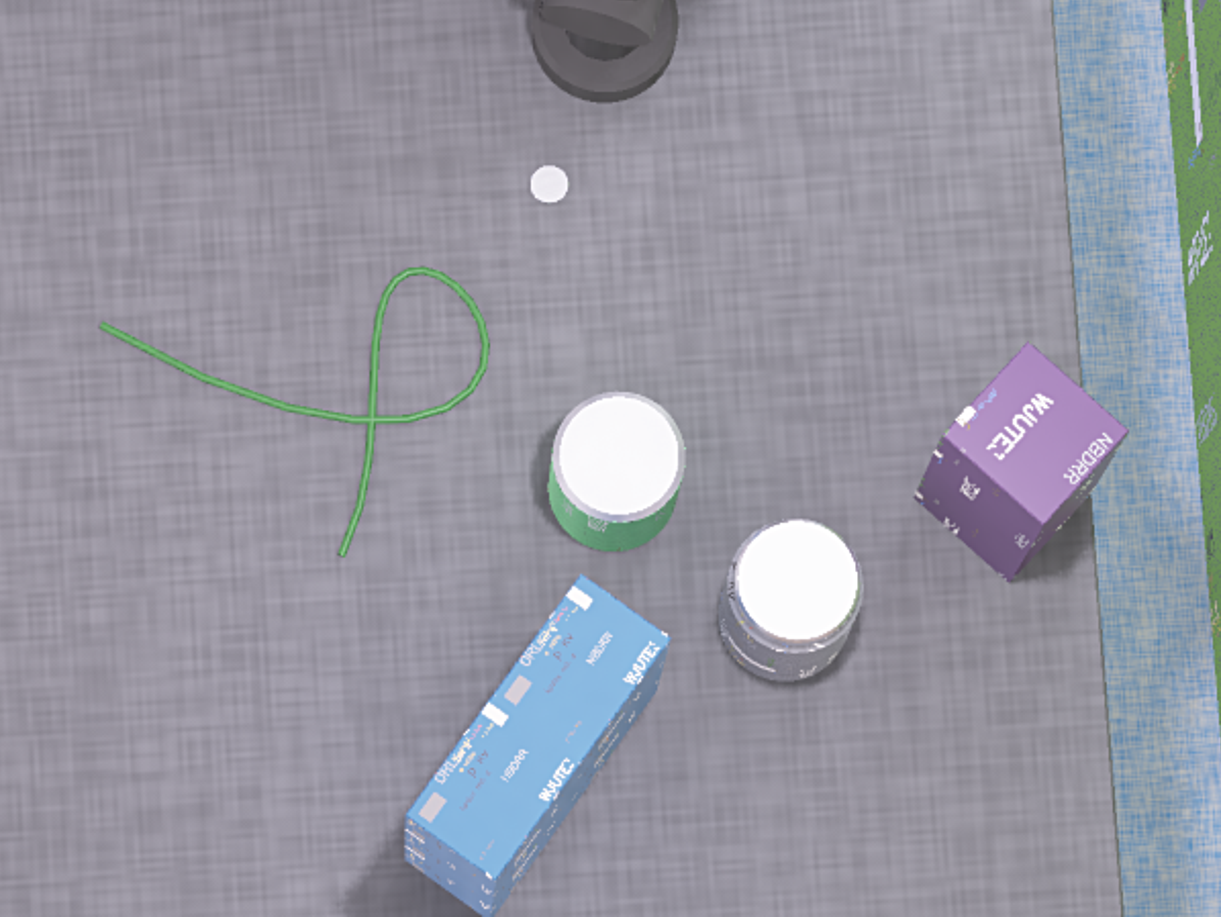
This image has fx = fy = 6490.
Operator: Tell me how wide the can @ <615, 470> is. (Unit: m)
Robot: roughly 0.07 m
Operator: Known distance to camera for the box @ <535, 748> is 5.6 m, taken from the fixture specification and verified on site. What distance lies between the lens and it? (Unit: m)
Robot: 5.6 m
